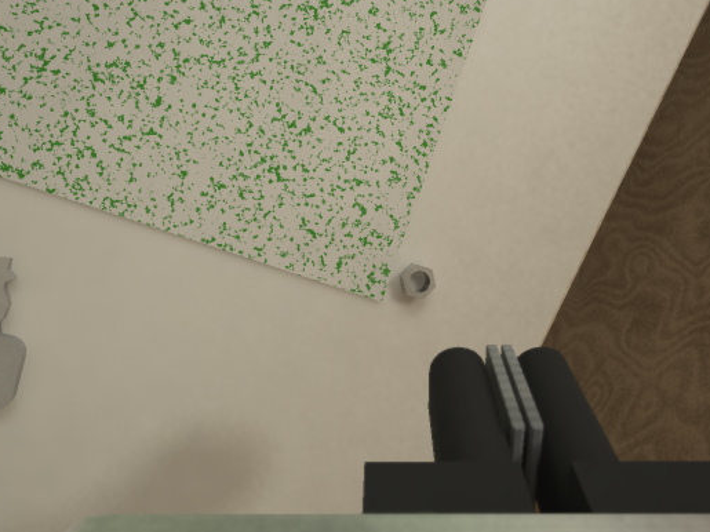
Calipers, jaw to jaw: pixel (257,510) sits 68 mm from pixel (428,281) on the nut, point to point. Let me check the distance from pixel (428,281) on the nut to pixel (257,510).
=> 68 mm
